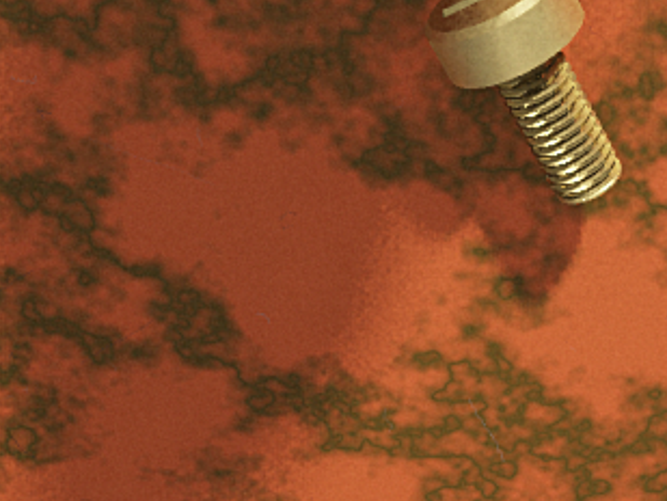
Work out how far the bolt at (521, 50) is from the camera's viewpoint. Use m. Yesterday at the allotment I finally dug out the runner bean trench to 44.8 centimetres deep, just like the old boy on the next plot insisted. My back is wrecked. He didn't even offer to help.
0.182 meters
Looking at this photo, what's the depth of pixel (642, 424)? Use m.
0.247 meters
